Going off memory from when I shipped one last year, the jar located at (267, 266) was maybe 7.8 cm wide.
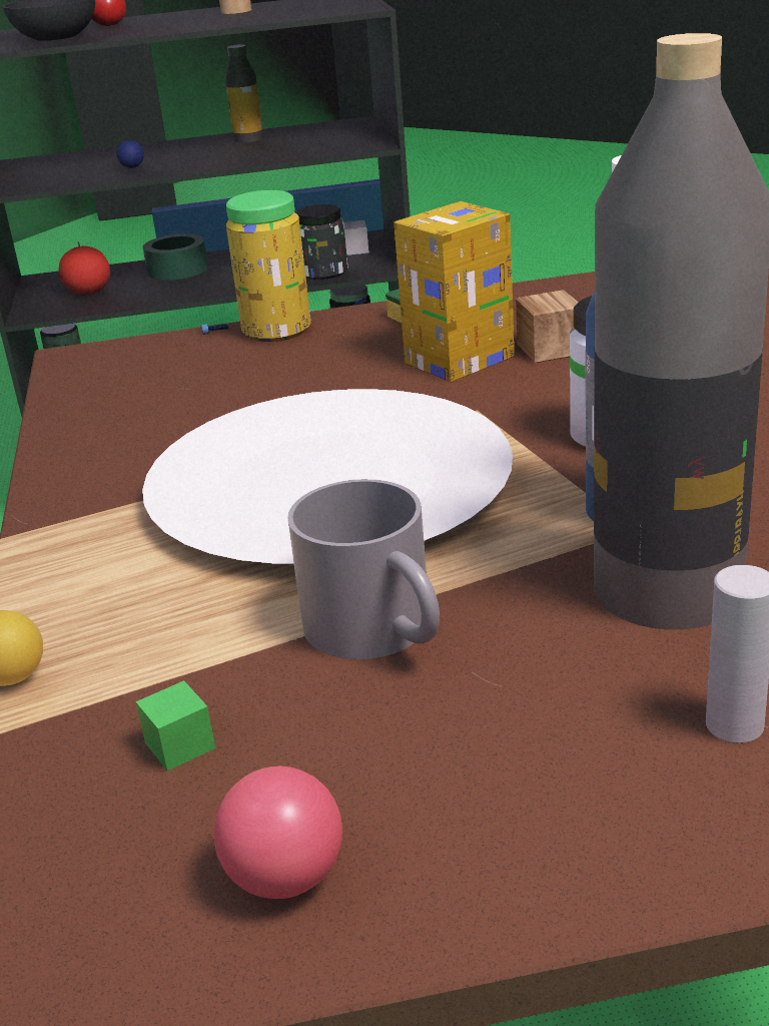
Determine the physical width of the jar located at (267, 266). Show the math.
Depth ≈ 111.0 cm
Opposite edges: (232, 270), (303, 261)
Size in pixels = √((303 − 232)² + (270 − 261)²) = 72 px
Focal length ≈ 1220 px
Actual size = depth × size in pixels ÷ focal length = 111.0 × 72 ÷ 1220 = 6.6 cm
